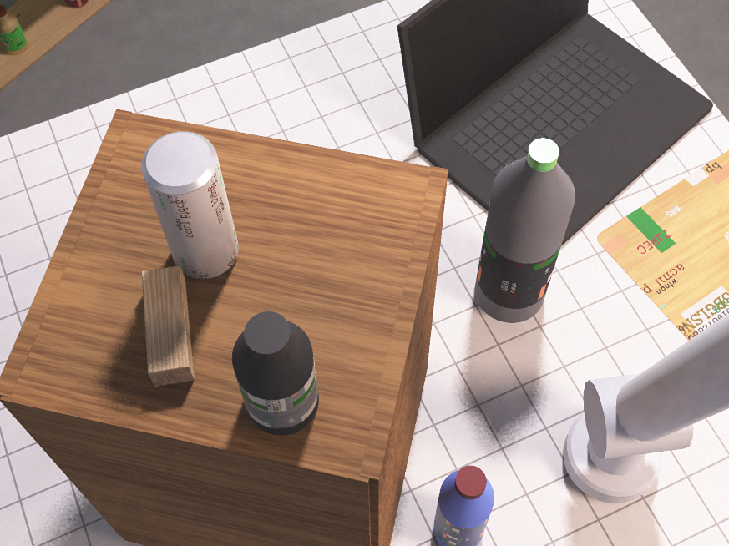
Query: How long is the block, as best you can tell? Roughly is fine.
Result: 9 cm.
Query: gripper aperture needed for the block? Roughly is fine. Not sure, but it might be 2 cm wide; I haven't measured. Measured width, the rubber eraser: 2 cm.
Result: 3 cm.
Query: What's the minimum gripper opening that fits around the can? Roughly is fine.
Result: 5 cm.
